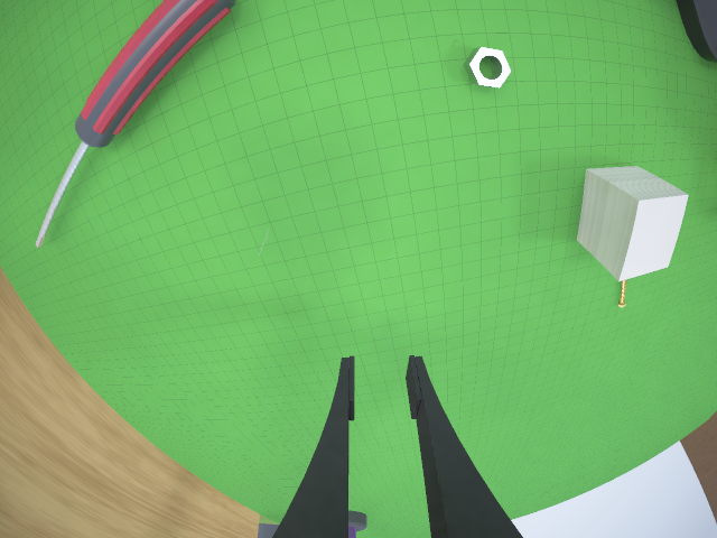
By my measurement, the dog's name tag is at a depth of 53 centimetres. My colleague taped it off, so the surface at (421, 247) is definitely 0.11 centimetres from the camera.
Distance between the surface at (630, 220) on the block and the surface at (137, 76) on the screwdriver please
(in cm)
17.1 centimetres
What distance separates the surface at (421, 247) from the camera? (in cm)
About 12.6 centimetres, going by the photo. Is 0.11 centimetres a typo?
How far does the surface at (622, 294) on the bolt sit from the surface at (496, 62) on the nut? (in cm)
14.8 centimetres
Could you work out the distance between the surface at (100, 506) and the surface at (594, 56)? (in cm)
66.7 centimetres
